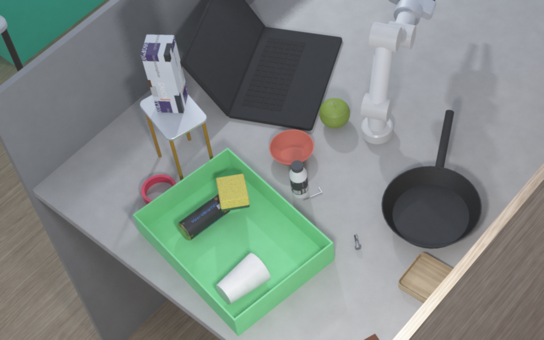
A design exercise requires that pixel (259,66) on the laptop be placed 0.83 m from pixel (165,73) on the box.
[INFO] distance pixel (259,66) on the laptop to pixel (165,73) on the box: 0.51 m
